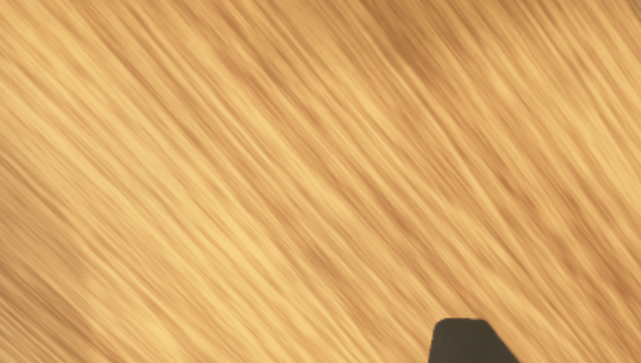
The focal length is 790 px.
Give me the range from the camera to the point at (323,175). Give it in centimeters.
Roughly 20.7 cm
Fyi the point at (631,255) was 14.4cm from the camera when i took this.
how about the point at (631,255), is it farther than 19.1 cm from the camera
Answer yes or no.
No
